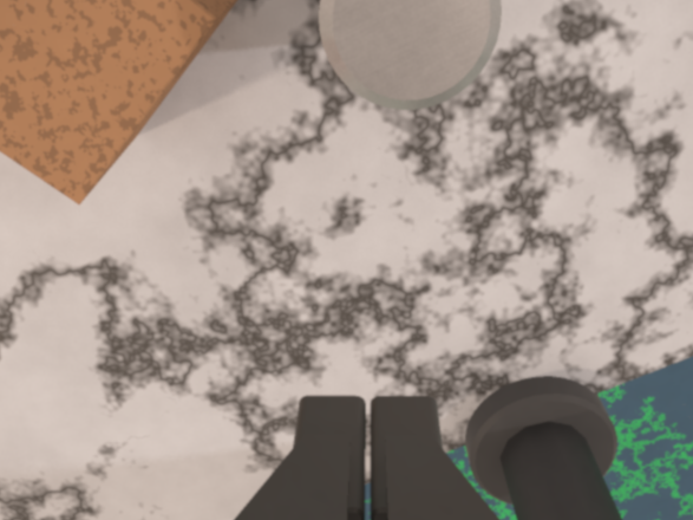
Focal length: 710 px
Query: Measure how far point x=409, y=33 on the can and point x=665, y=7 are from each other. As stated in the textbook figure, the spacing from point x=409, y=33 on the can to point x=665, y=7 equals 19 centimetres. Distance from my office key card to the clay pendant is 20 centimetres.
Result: 19 centimetres.
